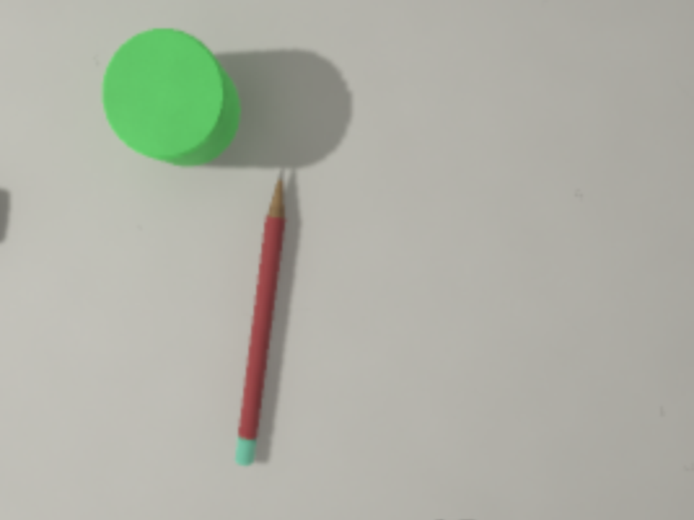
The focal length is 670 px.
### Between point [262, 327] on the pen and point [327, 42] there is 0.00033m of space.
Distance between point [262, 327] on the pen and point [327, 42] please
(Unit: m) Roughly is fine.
That 0.00033m doesn't fit this picture. I'd estimate 0.1m.

